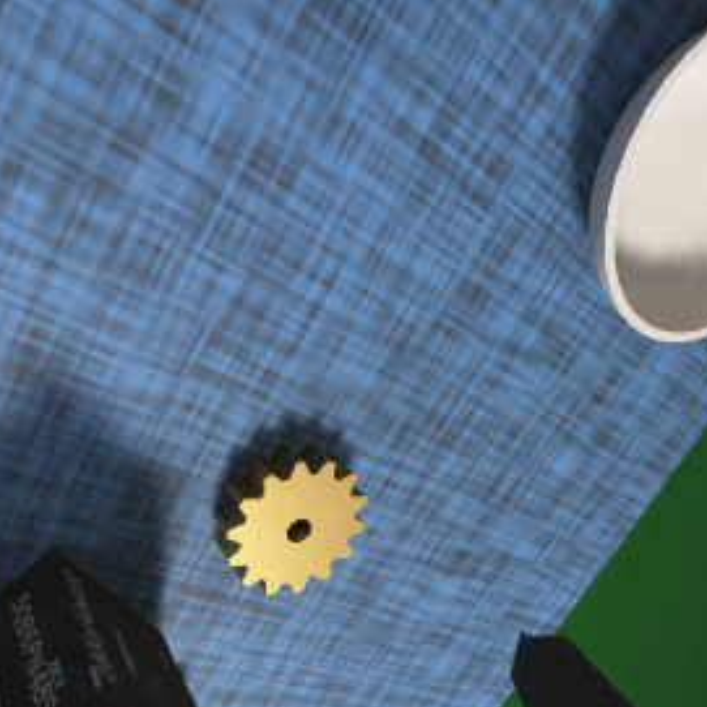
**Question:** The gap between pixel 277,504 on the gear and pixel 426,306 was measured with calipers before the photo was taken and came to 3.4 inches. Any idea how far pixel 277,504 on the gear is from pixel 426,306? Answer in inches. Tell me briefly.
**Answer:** I'll go with the given 3.4 inches.

